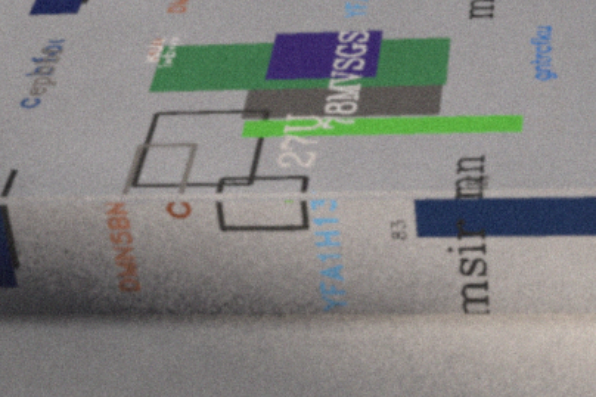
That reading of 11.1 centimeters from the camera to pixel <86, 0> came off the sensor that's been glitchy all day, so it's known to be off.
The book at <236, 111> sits 36.2 centimeters from the camera.
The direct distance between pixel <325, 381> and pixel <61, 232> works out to 5.4 centimeters.
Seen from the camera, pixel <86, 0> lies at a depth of 40.4 centimeters.
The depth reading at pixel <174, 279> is 35.1 centimeters.
